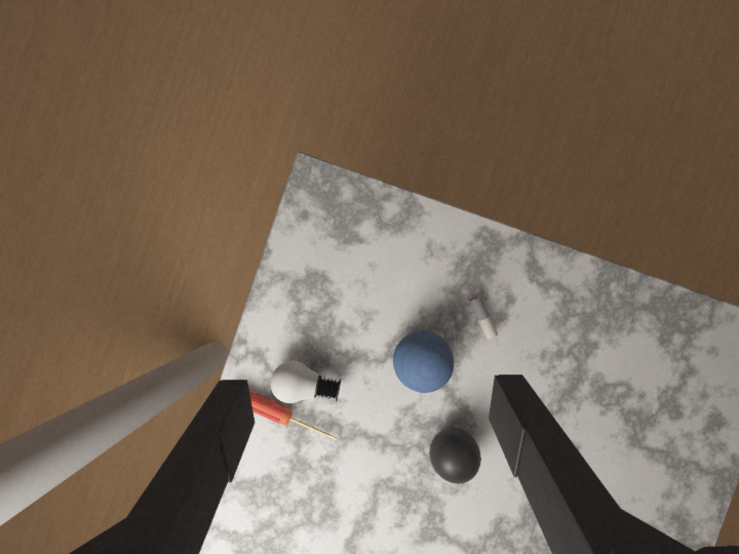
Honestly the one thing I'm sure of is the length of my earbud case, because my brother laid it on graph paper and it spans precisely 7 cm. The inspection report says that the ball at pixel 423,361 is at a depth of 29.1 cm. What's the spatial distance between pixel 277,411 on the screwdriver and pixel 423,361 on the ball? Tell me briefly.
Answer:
14.7 cm
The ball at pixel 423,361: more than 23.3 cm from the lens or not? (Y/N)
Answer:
Y
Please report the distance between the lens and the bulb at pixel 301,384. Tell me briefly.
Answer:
Depth: 31 cm.
